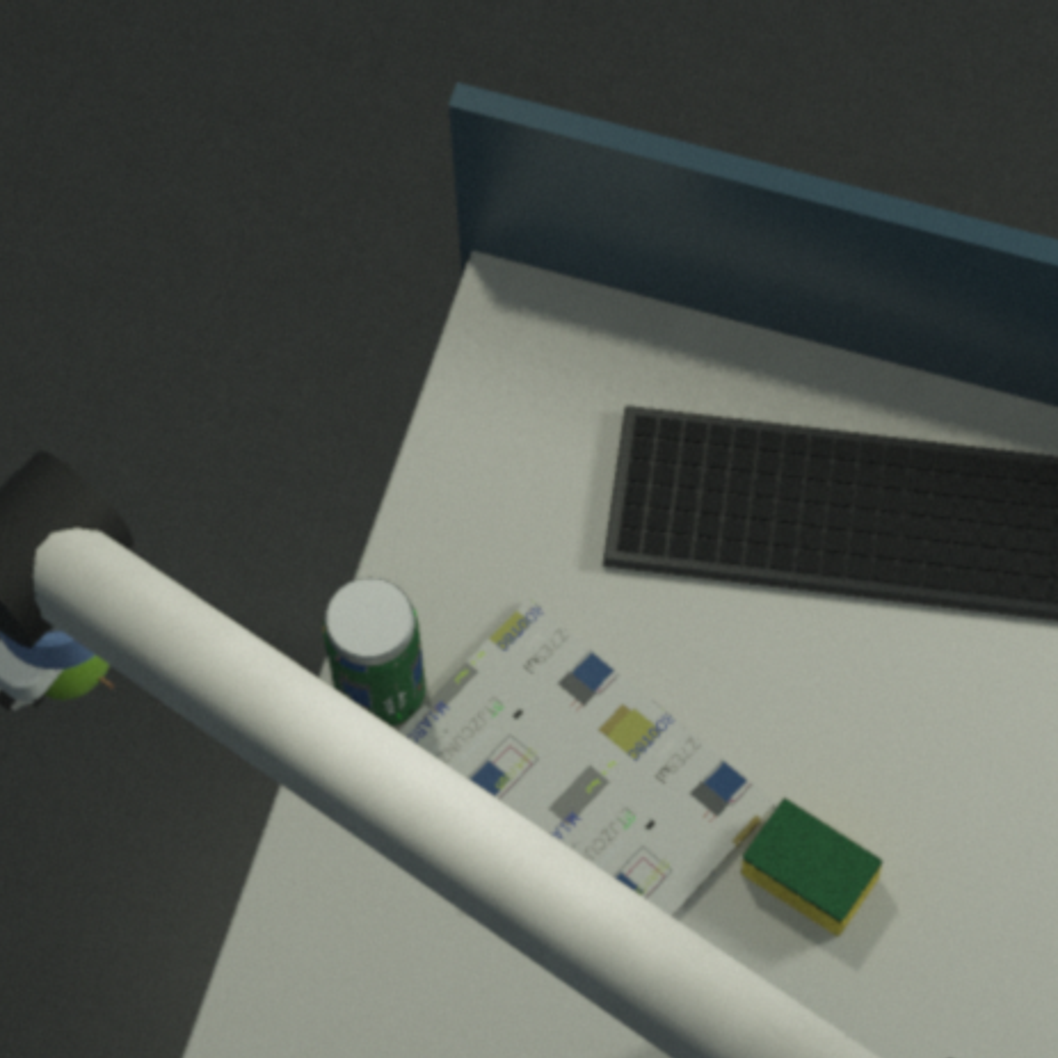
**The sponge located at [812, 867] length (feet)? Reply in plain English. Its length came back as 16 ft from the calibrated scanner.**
16 ft can't be right. It looks like about 0.3 ft.

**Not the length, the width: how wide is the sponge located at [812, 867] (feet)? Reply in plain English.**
Maybe 0.2 ft.

